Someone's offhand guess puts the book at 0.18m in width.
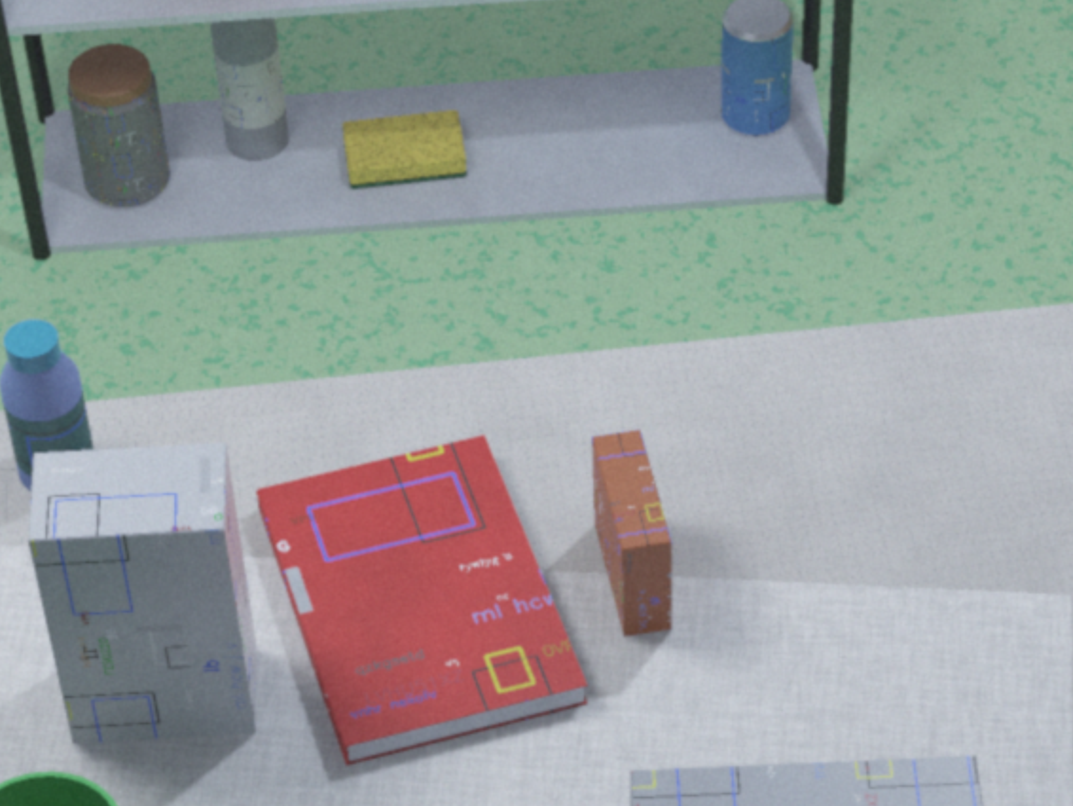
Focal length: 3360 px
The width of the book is 0.14m.
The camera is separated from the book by 1.84m.
